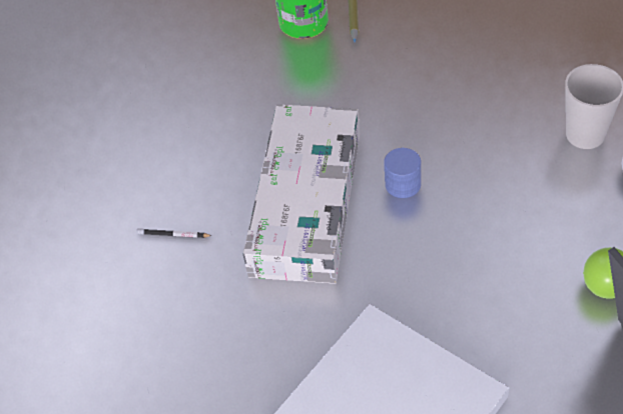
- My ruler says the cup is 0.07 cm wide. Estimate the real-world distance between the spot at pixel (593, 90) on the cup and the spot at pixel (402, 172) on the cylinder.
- 0.29m
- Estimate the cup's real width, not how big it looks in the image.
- About 0.07m, going by the photo. Is 0.07 cm a typo?
